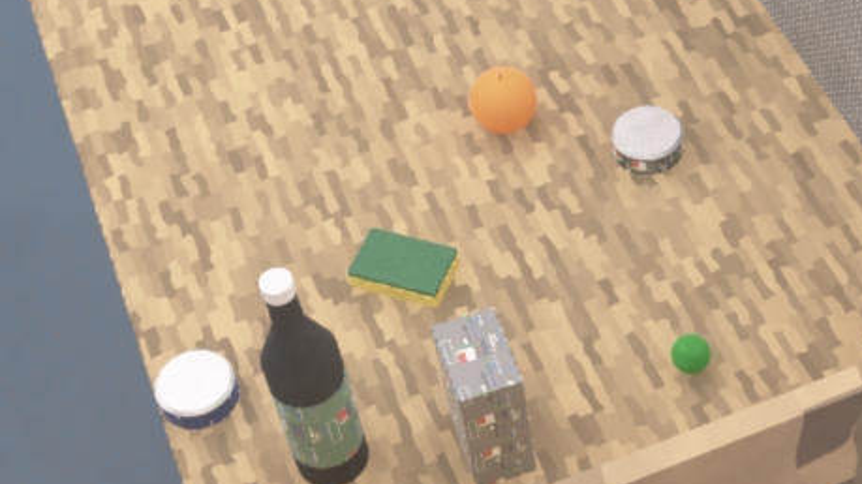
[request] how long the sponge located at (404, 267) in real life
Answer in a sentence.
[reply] It measures roughly 0.11 m.
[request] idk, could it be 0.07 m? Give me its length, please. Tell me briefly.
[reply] 0.11 m or so.
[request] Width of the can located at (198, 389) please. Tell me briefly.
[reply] The can located at (198, 389): about 0.08 m.
